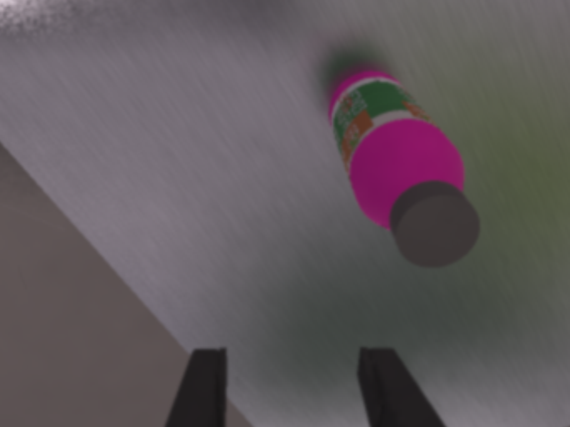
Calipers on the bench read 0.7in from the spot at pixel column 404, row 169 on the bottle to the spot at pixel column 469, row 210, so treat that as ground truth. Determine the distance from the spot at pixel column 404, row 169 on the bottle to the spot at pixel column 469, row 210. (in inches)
0.7
